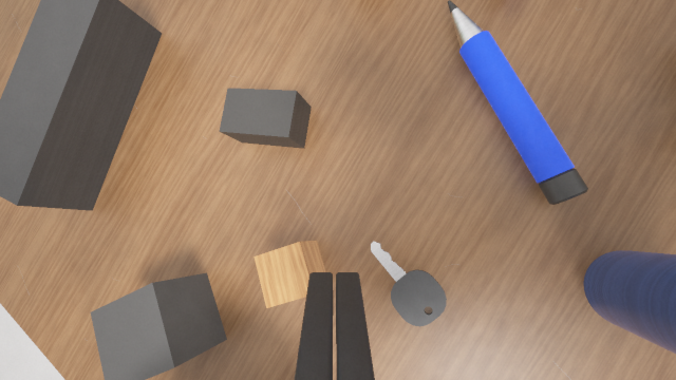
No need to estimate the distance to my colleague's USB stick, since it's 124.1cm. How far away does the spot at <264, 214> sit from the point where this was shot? 18.8cm
